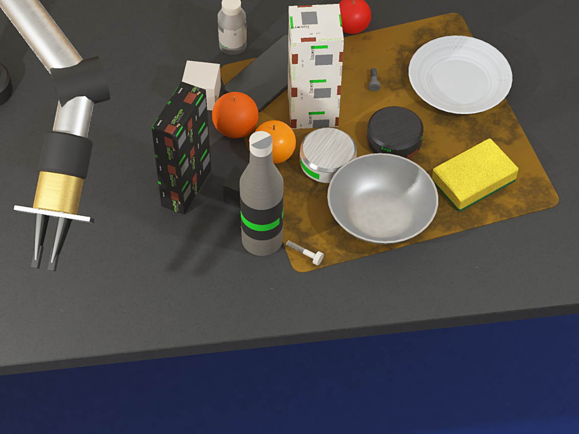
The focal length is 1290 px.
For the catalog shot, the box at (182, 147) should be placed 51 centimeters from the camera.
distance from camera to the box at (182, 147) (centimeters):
180
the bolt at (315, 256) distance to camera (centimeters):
185
